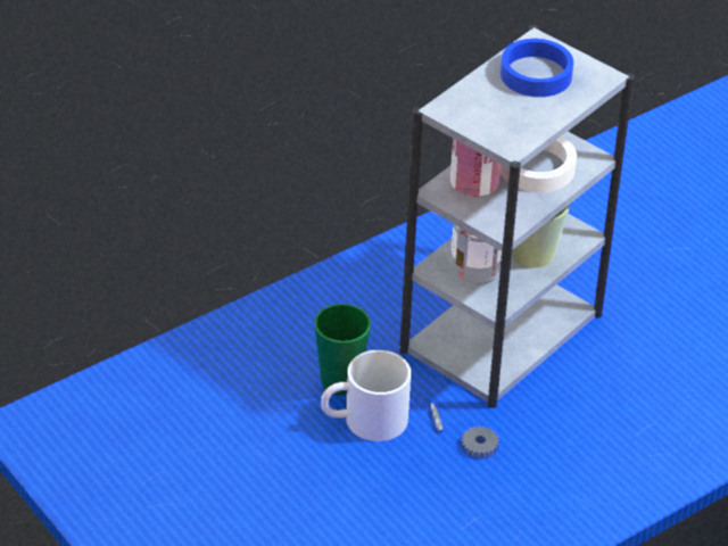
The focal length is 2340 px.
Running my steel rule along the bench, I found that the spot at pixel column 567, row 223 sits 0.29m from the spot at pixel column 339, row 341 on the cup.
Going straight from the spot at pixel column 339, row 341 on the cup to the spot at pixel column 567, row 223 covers 0.29m.
